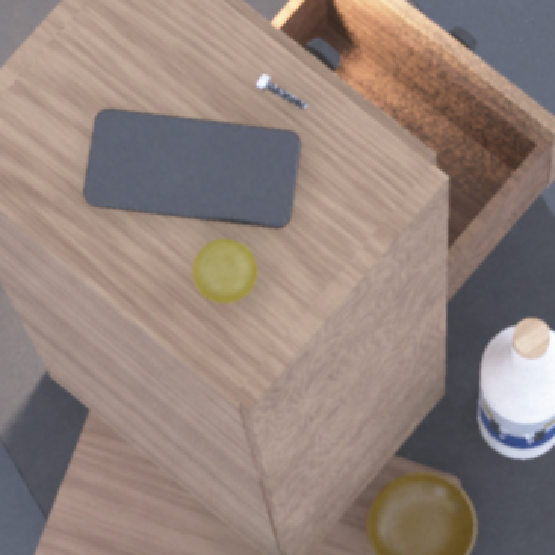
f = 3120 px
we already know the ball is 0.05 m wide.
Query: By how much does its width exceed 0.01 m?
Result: 0.04 m
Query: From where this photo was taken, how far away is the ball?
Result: 2.45 m
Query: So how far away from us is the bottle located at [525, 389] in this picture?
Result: 3.03 m
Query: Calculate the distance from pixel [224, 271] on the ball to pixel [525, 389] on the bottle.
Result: 0.66 m
